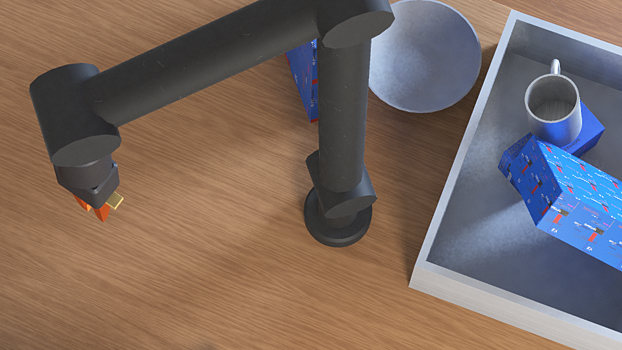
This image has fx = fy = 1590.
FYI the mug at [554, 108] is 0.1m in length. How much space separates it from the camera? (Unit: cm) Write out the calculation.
True span ≈ 10.0 cm (given)
Edges: (547, 74), (560, 146)
Apparent span = √((560 − 547)² + (146 − 74)²) = 73 px
Distance = focal length × true span ÷ apparent span = 1590 × 10.0 ÷ 73 = 217.8 cm
